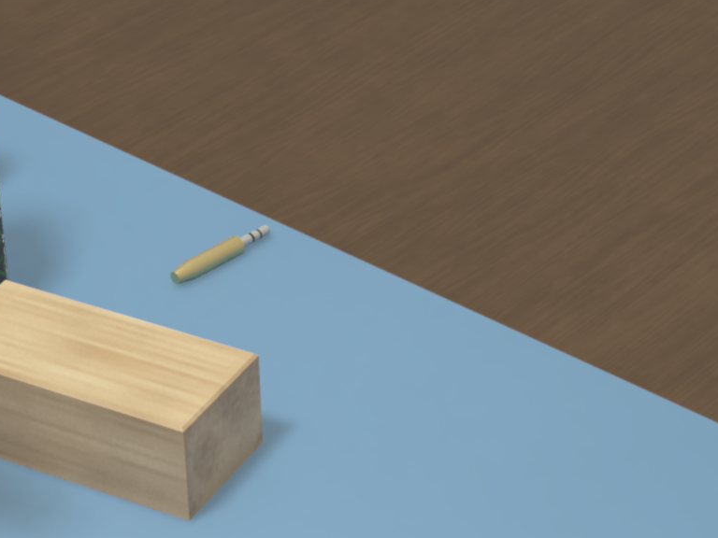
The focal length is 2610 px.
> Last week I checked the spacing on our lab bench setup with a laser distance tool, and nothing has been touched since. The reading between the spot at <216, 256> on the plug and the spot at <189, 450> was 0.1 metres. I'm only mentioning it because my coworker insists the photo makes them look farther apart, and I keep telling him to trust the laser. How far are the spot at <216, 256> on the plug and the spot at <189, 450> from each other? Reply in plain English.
0.1 metres, going by the figure you gave.
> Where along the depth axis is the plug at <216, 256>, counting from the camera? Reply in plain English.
It's 0.647 metres away.
